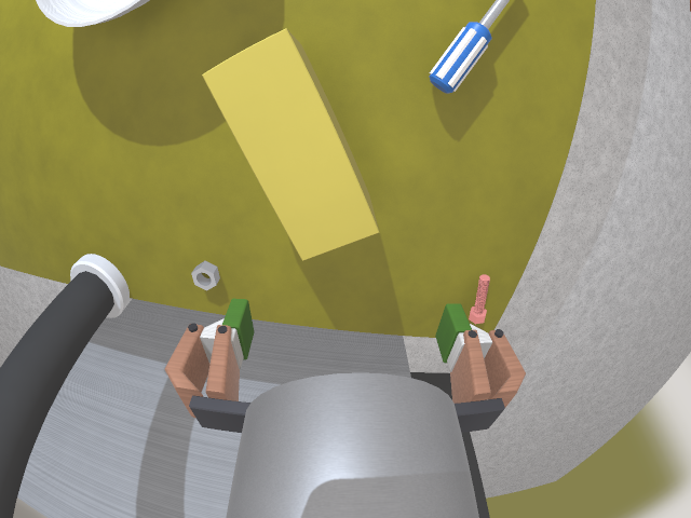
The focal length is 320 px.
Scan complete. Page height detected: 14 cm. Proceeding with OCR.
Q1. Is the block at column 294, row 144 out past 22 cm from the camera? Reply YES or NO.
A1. NO

